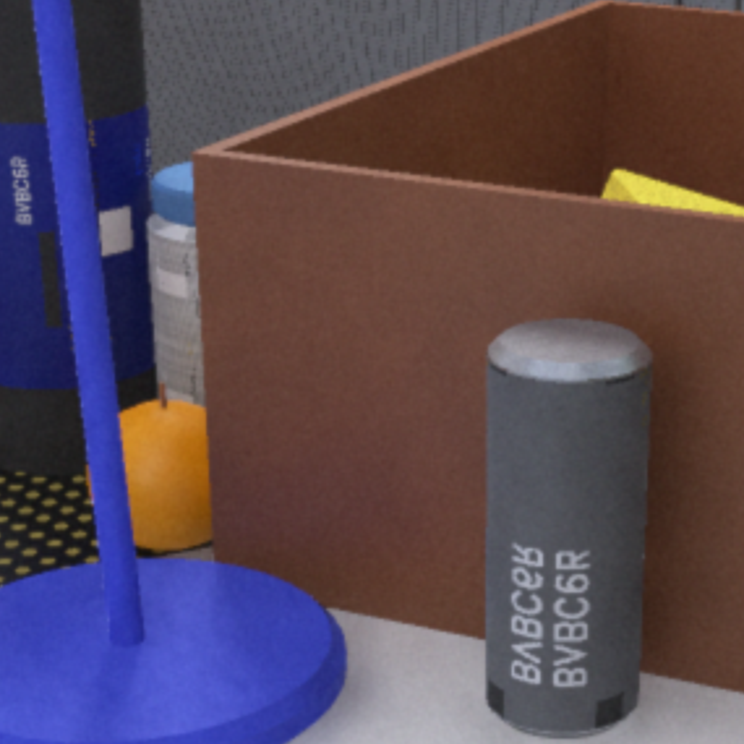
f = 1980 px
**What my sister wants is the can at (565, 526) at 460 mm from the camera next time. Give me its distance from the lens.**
632 mm

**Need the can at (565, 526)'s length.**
139 mm

